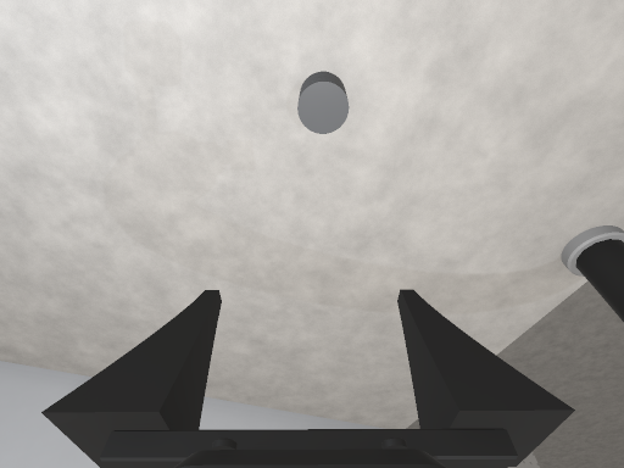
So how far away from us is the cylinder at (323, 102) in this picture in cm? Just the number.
34.4
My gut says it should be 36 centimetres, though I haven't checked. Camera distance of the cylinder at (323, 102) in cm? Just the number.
34.4
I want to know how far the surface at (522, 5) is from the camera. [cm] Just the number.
32.9
